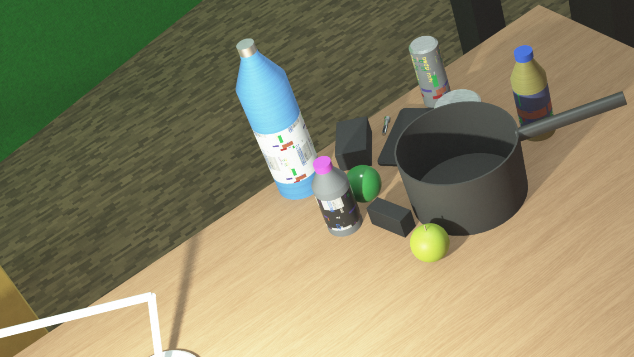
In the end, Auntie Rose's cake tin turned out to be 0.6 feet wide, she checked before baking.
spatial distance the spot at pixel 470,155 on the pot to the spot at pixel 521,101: 0.4 feet
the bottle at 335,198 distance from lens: 5.5 feet
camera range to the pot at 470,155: 5.8 feet
